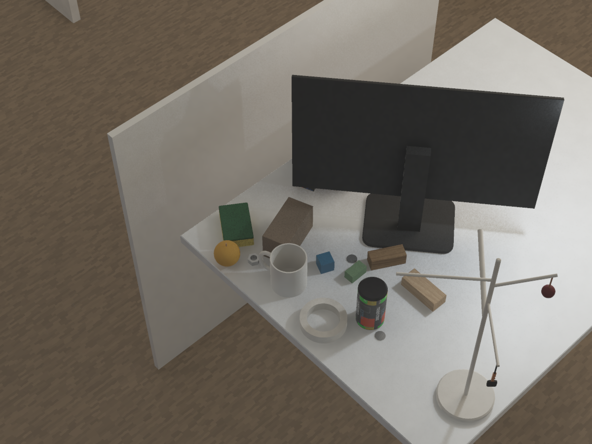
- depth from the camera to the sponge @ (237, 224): 2.52 m
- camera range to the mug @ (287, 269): 2.47 m
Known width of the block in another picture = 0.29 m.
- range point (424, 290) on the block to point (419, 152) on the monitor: 0.32 m
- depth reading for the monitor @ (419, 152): 2.33 m
